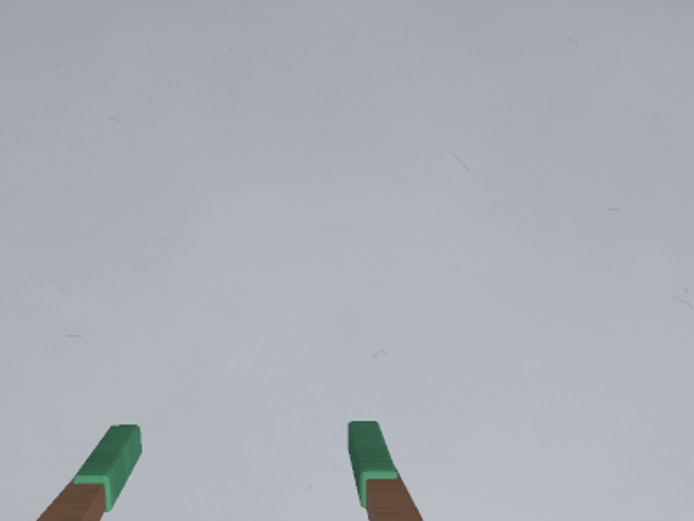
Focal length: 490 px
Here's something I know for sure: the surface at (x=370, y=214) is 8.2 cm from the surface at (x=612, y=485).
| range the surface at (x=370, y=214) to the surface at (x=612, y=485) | 8.2 cm |
